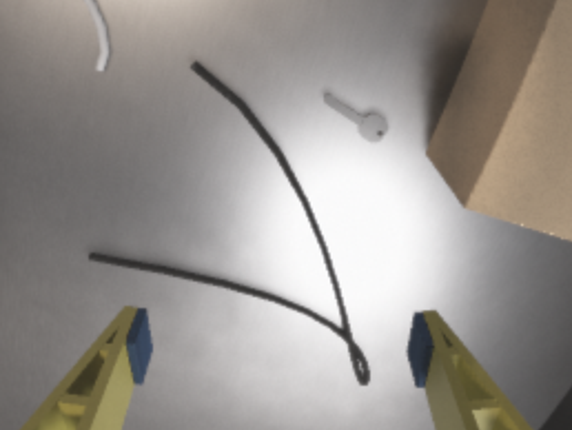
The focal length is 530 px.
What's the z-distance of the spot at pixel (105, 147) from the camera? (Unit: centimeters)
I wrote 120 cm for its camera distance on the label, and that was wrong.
~36.1 centimeters
